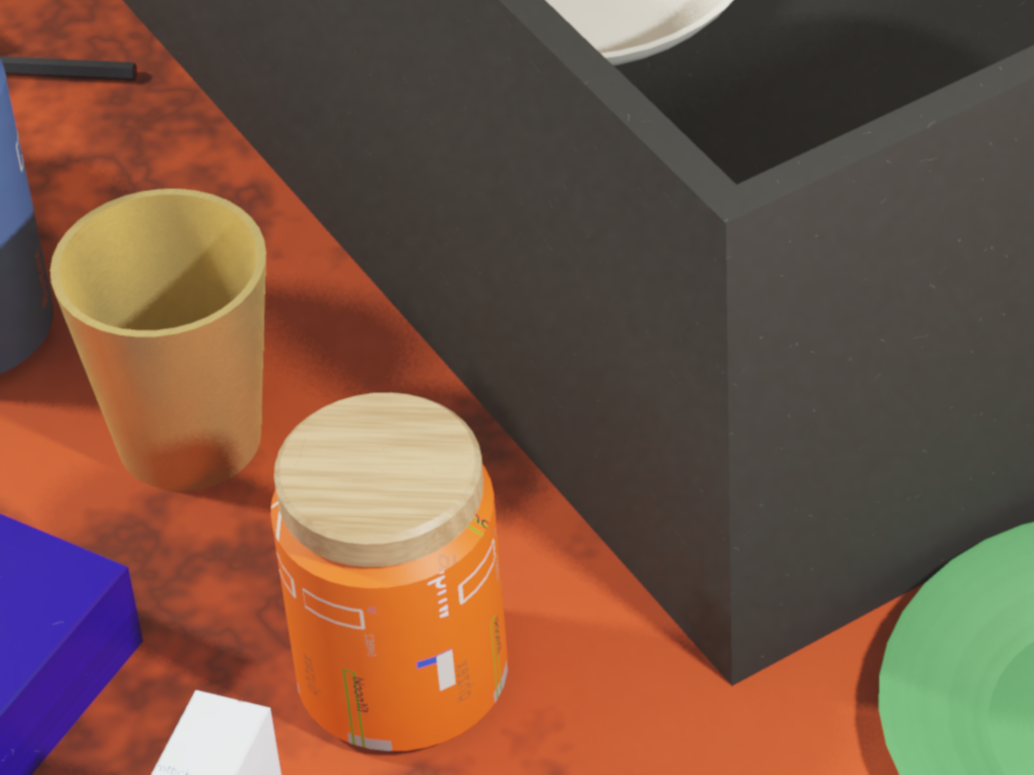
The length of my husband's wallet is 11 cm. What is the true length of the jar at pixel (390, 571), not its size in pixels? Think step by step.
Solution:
Depth ≈ 115.0 cm
Edge pixels: (365, 394), (419, 747)
Span in pixels = √((419 − 365)² + (747 − 394)²) = 357 px
Focal length ≈ 3410 px
Actual span = depth × span in pixels ÷ focal length = 115.0 × 357 ÷ 3410 = 12.0 cm
